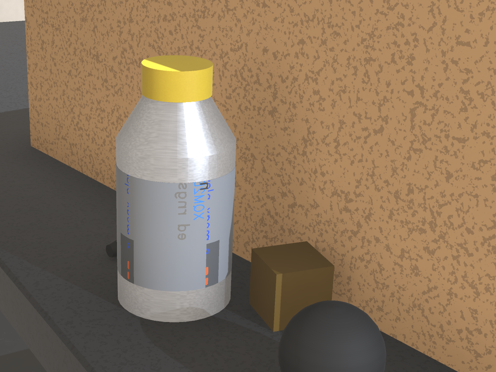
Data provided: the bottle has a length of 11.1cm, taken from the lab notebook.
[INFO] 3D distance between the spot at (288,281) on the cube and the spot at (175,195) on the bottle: 5.8cm
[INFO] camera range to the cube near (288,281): 37.1cm
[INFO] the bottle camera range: 36.1cm
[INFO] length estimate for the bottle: 11.1cm
